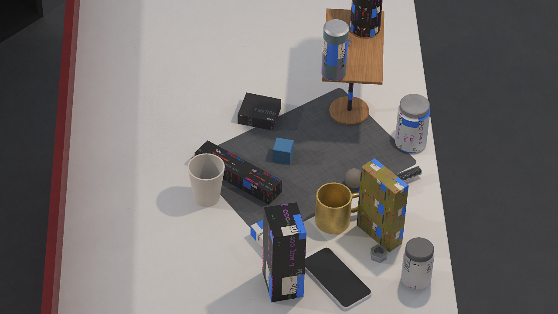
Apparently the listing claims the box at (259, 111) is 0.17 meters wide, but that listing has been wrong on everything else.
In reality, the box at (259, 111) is 0.09 meters wide.
